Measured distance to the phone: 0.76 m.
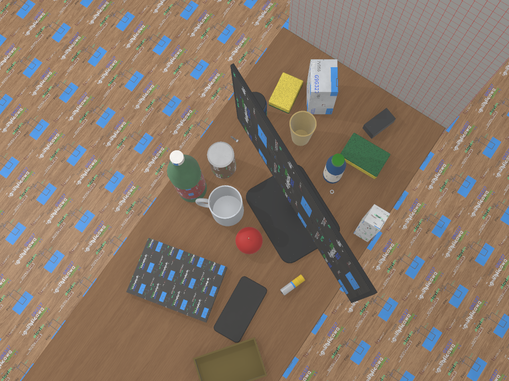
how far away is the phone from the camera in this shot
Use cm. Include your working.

Distance ~ 76.0 cm (as stated)
Answer: 76.0 cm
